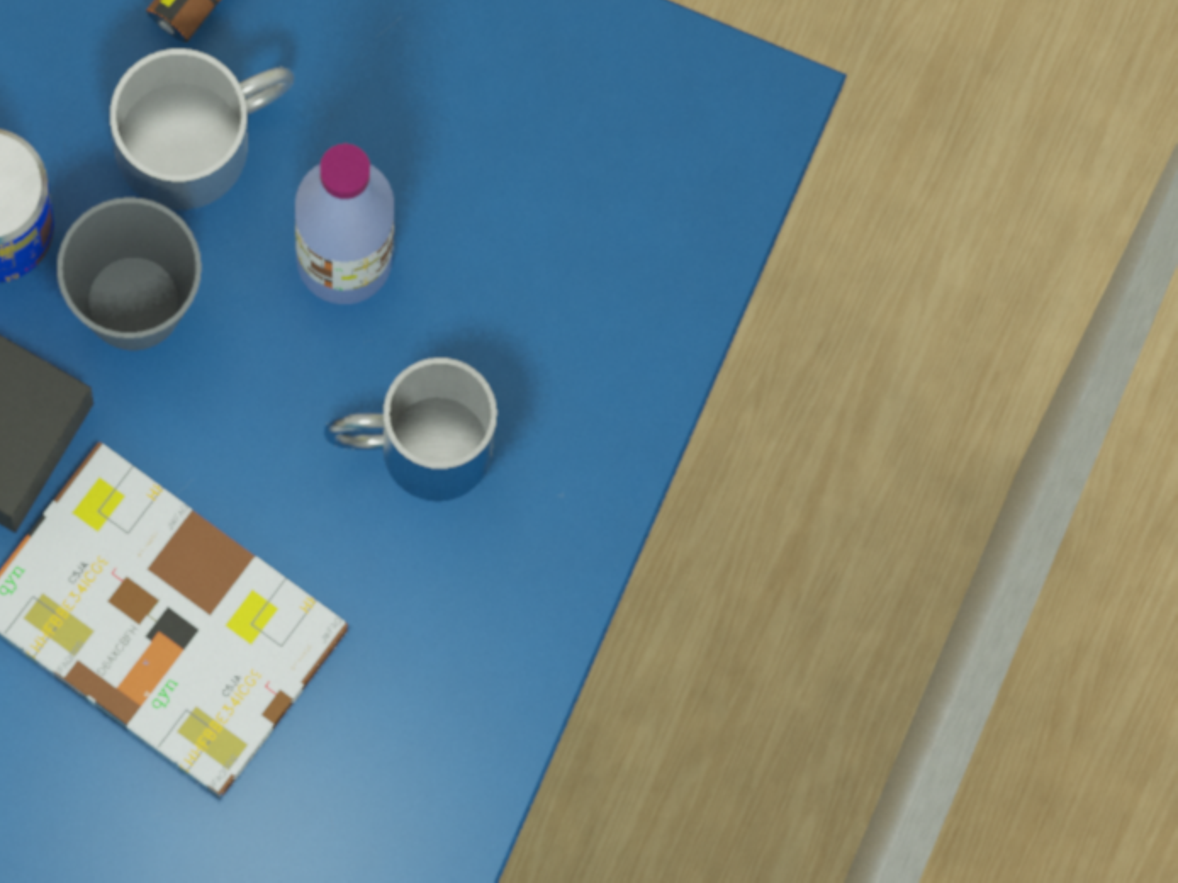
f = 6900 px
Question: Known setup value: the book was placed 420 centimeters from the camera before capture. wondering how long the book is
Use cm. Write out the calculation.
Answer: Depth ~ 420.0 cm (given)
Endpoints: (34, 526), (285, 712)
Size in pixels = sqrt((285 - 34)**2 + (712 - 526)**2) = 312 px
Actual size = depth * size in pixels / focal length = 420.0 * 312 / 6900 = 19.0 cm
